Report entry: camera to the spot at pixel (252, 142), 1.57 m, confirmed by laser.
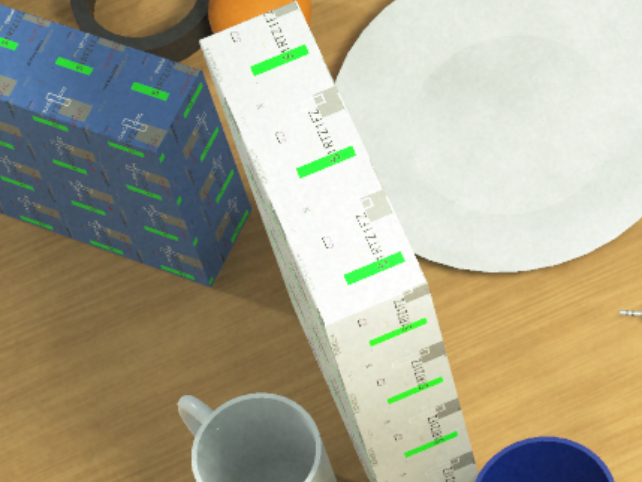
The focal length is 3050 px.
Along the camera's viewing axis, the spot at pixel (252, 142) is 1.57 m out.
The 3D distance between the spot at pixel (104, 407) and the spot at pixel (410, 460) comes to 0.26 m.
